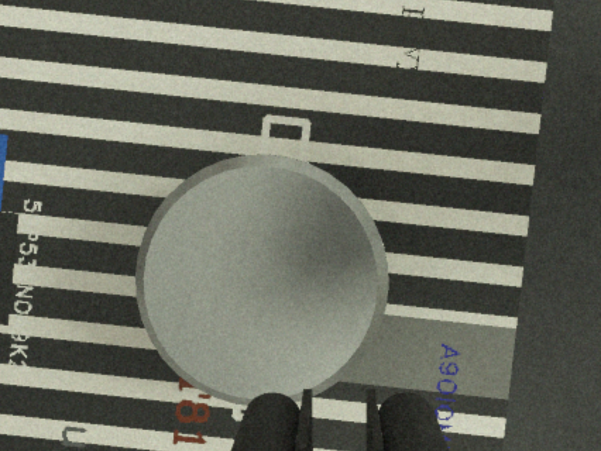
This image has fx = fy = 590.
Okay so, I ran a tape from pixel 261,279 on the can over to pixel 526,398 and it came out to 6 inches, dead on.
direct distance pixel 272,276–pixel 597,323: 7 inches
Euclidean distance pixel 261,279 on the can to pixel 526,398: 6 inches
